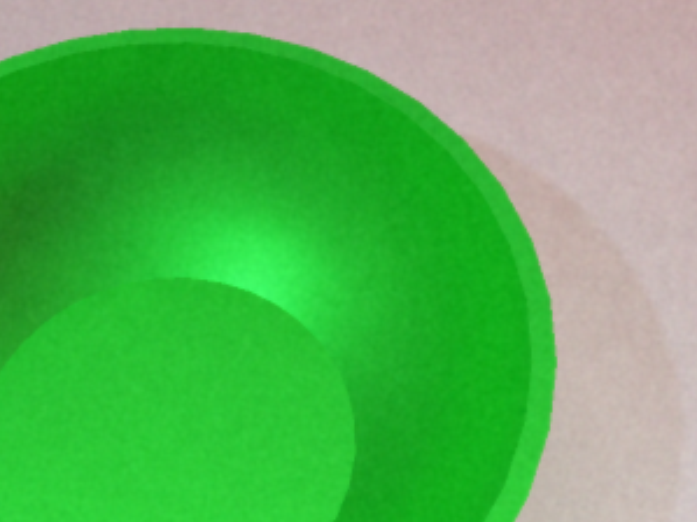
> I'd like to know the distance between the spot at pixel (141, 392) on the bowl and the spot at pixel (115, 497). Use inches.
~0.7 inches
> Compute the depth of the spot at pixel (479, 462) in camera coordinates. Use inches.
~7.5 inches
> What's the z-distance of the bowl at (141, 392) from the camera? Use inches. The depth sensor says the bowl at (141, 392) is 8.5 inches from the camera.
8.5 inches
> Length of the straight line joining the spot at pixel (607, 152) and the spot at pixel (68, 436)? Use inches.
~3.9 inches
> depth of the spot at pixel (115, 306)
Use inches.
~8.8 inches
